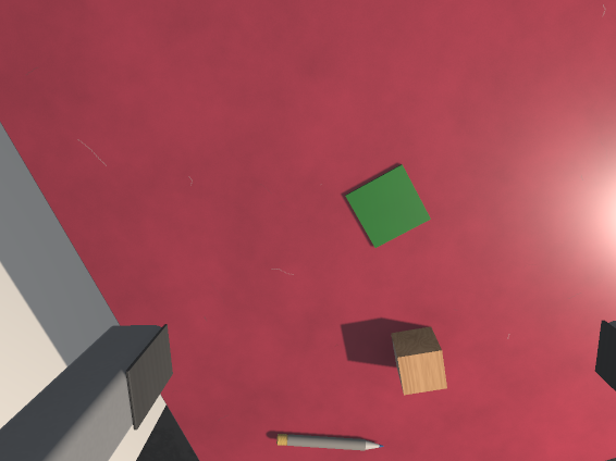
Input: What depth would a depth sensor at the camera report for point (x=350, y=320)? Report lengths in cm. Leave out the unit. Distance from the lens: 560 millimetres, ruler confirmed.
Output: 56
